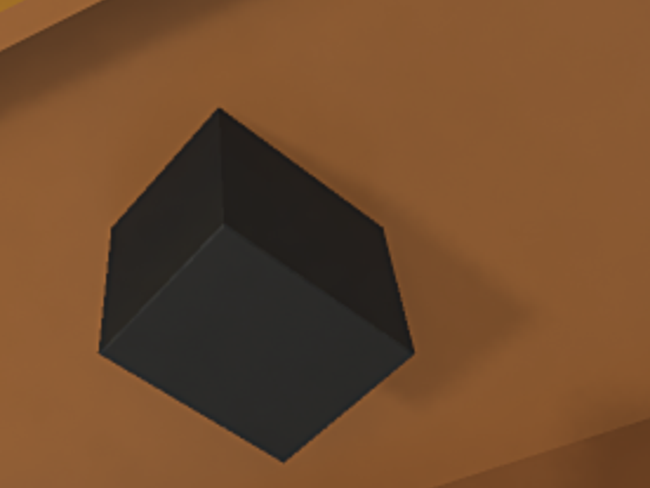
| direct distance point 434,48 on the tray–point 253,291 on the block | 0.053 meters |
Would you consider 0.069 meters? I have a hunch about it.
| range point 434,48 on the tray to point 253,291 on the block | 0.053 meters |
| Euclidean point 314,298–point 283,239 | 0.01 meters |
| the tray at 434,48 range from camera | 0.185 meters |
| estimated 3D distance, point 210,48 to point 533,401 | 0.103 meters |
